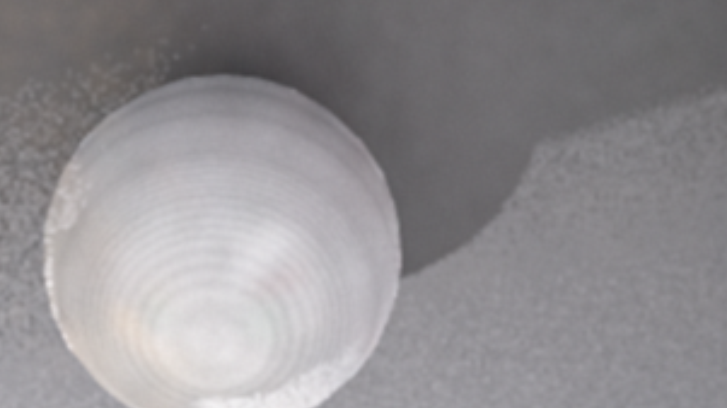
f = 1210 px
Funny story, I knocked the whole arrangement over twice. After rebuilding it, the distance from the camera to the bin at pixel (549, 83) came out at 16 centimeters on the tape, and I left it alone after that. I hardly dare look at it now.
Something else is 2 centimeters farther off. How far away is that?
That would be 18 centimeters.
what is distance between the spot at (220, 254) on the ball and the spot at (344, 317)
I get 1.6 centimeters.
